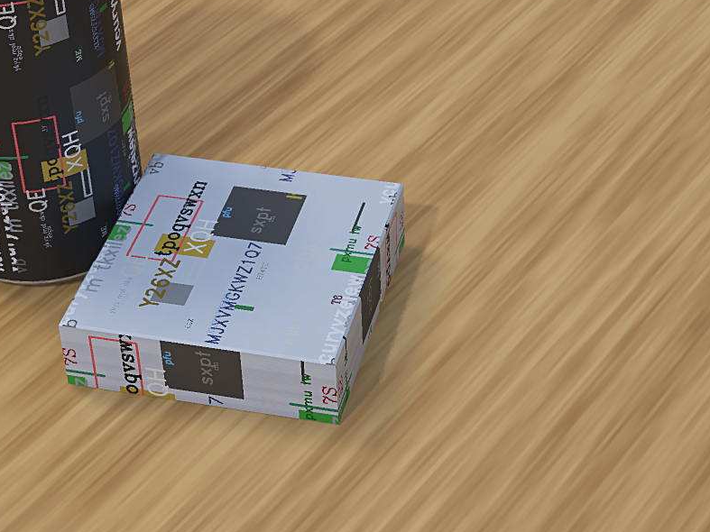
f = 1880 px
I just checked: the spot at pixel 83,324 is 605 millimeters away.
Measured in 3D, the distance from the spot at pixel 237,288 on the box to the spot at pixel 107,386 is 54 millimeters.
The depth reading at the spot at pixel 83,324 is 605 millimeters.
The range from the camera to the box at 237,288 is 617 millimeters.
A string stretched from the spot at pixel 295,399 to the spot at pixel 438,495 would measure 57 millimeters.
